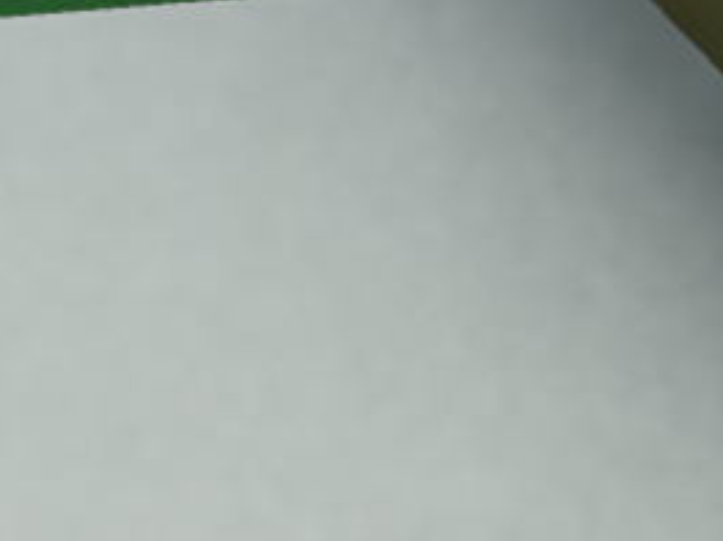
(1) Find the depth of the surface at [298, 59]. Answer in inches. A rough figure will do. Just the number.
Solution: 25
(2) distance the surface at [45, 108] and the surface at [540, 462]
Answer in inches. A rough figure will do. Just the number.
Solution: 9
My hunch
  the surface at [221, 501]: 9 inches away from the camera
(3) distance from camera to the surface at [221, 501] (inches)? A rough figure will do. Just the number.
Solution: 18
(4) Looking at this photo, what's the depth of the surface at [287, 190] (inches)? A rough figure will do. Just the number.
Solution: 23
